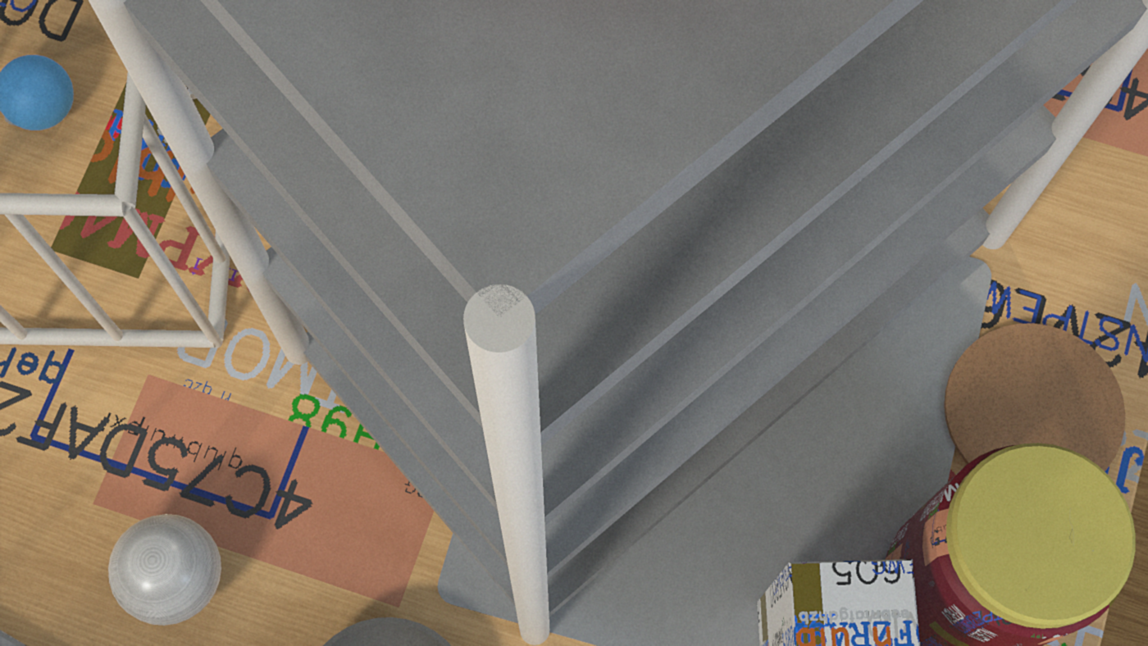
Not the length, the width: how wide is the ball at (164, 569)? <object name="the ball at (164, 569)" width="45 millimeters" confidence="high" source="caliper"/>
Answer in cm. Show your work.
Actual span = 4.5 cm (as stated)
So the width is 4.5 cm.
